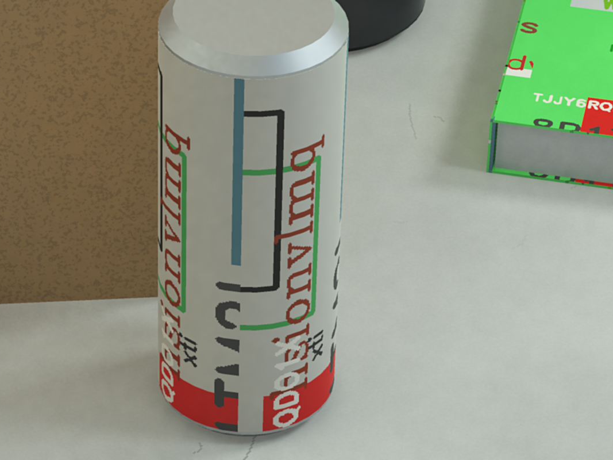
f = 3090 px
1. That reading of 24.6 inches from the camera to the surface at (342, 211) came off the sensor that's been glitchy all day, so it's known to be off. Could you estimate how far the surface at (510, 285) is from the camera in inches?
Approximately 38.6 inches
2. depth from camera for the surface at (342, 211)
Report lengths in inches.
Approximately 39.8 inches
